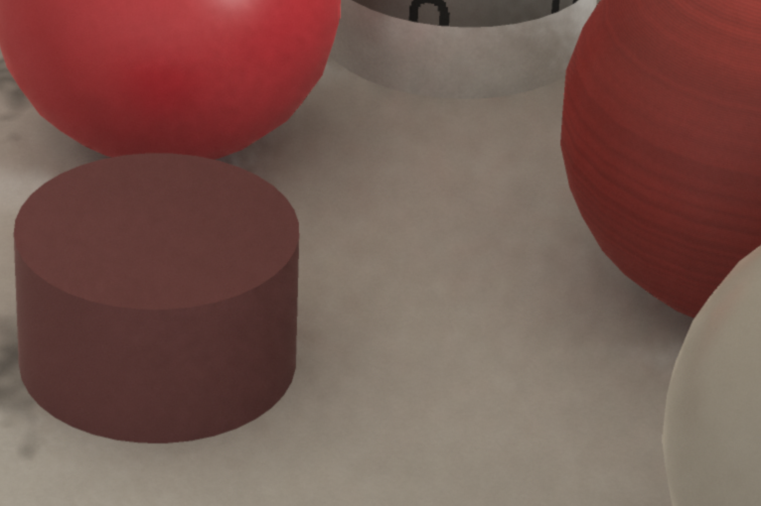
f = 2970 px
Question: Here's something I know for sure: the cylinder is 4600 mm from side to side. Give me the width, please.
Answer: It looks closer to 43 mm, so I'd double-check that 4600 mm.

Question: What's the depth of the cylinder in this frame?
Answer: 443 mm

